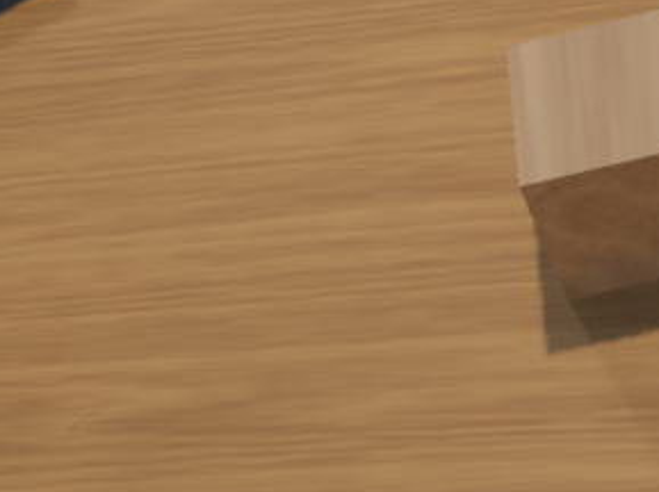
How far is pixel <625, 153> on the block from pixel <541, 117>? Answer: 20 mm.
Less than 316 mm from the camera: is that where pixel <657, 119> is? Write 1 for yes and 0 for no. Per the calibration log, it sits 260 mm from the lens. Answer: 1
